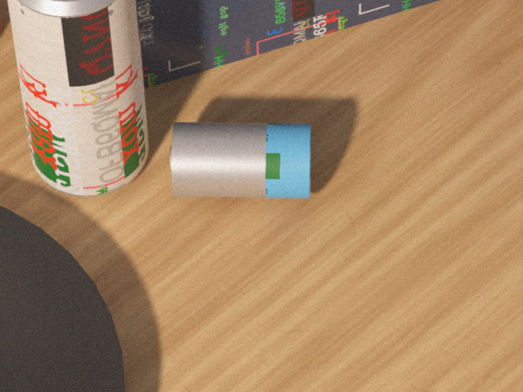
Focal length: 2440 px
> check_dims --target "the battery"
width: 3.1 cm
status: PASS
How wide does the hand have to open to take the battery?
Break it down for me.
Physical size: about 3.1 cm, as given
So the width is 3.1 cm.
